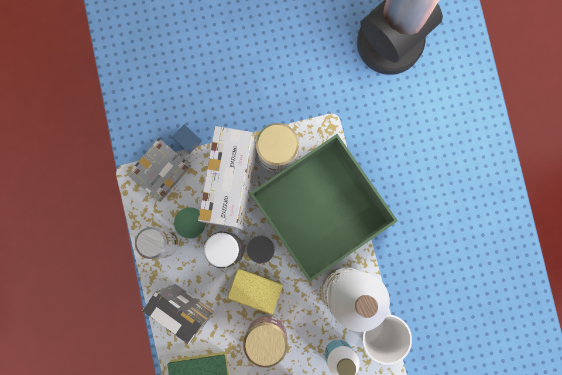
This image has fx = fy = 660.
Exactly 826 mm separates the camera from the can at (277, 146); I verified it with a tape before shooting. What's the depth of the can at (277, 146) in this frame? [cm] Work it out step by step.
Depth = 82.6 cm (your figure)
There's nothing to calculate: the depth is 82.6 cm.
